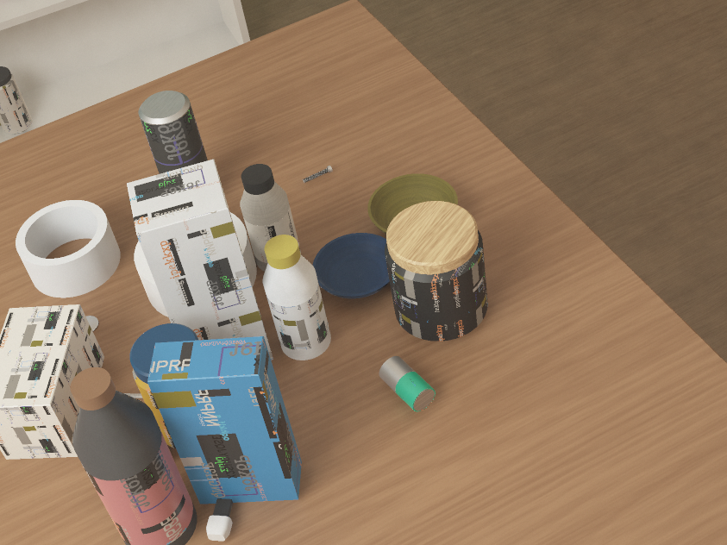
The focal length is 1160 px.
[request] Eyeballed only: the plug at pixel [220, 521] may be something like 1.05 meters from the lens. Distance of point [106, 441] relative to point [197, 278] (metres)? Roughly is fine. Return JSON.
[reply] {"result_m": 0.19}
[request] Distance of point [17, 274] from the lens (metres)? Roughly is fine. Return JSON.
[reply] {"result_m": 1.23}
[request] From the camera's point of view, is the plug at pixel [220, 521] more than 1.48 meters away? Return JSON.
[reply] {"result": false}
